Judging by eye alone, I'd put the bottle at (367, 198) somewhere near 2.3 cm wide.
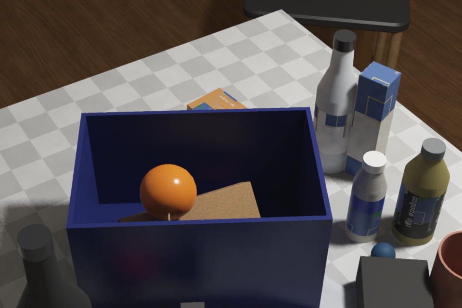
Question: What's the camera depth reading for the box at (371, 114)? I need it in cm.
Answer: Maybe 107.7 cm.

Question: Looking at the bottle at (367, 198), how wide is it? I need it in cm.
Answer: Something like 4.5 cm.

